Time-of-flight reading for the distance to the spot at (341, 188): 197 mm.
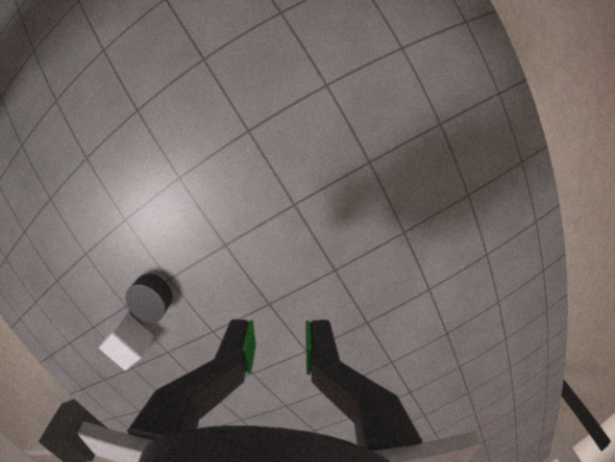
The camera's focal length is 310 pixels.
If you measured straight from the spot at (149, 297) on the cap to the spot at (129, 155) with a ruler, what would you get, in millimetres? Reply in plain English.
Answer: 102 mm
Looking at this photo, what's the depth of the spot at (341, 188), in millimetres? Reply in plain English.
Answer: From what you told me, 197 mm.
